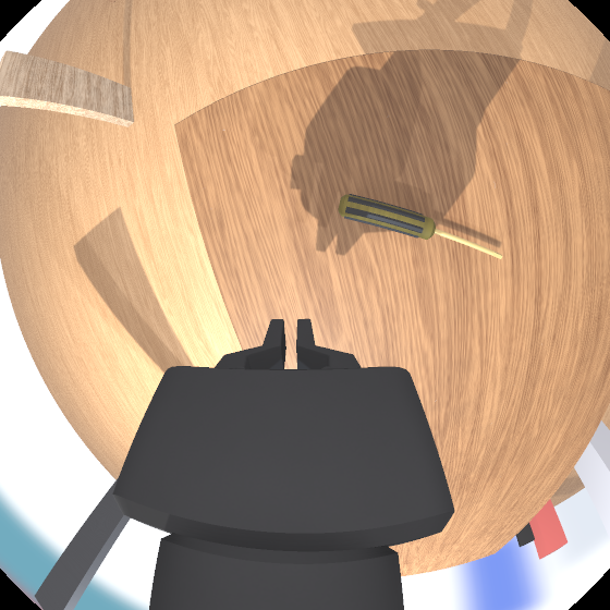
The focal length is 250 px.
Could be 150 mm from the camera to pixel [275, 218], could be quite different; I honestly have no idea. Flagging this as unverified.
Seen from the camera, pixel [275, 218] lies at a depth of 180 mm.
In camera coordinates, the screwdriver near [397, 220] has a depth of 151 mm.
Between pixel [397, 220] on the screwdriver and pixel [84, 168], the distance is 1918 mm.
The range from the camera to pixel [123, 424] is 1785 mm.
